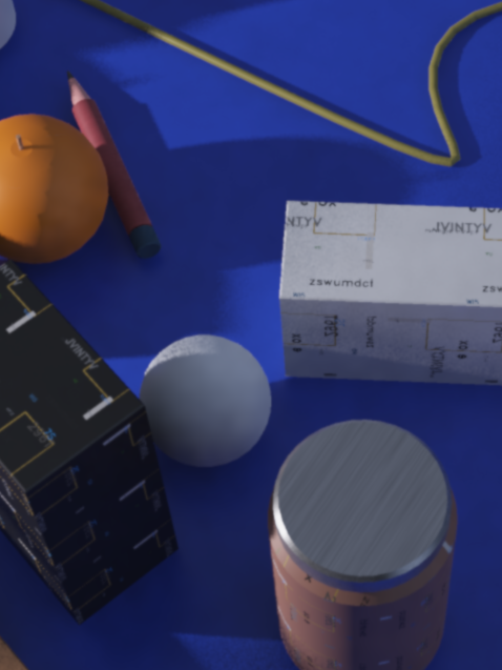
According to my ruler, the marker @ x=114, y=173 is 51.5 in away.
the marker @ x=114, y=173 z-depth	51.5 in.
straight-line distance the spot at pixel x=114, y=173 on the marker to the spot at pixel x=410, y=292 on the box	11.3 in.
